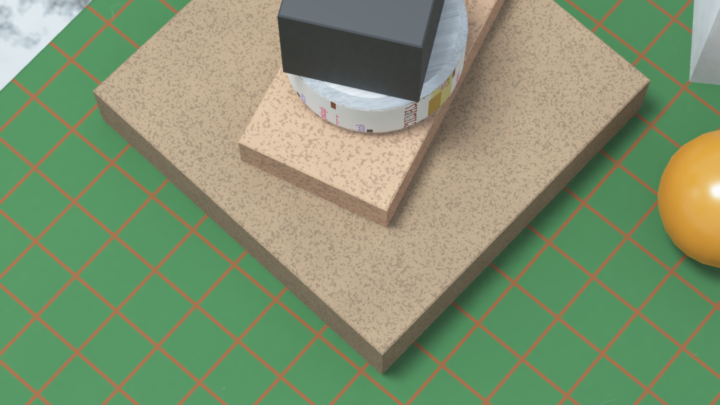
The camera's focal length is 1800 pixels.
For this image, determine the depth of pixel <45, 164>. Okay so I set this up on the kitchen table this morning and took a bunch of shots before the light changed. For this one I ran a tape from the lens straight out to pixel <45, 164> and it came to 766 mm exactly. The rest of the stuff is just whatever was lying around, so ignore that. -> 766 mm
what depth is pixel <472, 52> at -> 733 mm
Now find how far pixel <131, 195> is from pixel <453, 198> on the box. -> 139 mm
